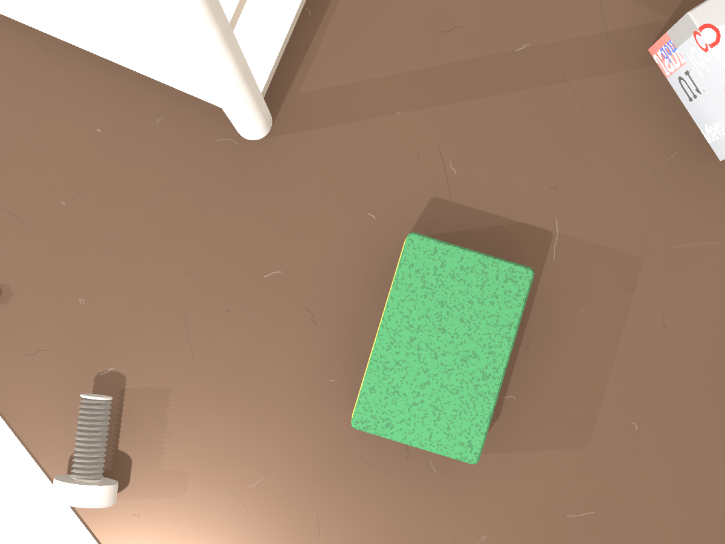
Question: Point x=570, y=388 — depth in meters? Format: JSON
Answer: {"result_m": 0.577}

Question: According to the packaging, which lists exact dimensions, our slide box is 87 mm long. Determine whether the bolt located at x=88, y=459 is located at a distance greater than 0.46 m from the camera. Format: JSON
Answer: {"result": true}

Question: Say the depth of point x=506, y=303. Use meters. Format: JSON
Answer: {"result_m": 0.542}

